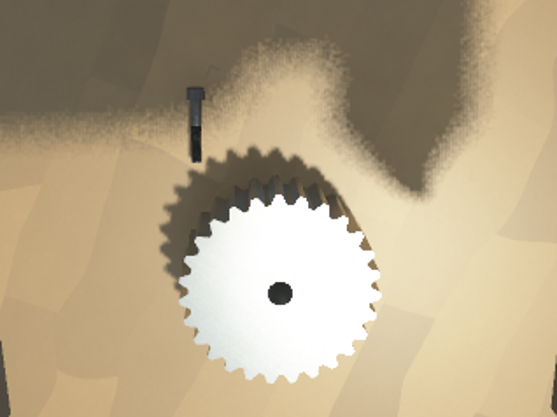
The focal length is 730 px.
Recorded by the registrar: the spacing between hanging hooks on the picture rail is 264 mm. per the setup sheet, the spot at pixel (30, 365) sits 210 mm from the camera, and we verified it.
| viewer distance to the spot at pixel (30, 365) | 210 mm |
